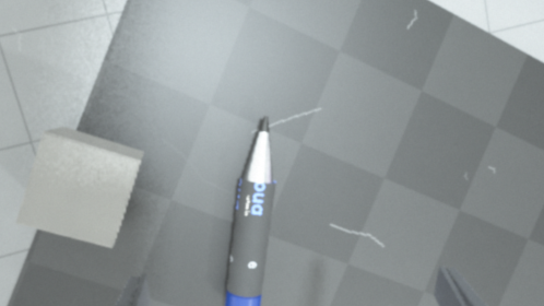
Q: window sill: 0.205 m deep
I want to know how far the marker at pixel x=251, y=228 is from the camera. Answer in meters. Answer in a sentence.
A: It's about 0.224 m away.
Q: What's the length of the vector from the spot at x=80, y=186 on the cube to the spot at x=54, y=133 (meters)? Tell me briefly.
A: roughly 0.023 m
